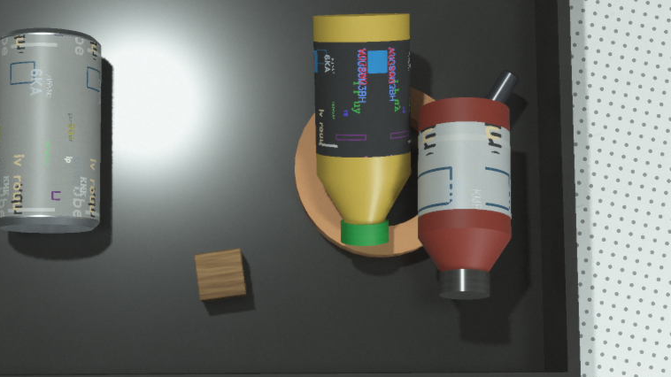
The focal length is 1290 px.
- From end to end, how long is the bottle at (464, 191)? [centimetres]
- 11.9 cm
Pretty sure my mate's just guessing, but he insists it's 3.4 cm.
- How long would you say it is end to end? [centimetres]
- 11.9 cm
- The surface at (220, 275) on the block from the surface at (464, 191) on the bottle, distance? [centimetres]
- 16.7 cm
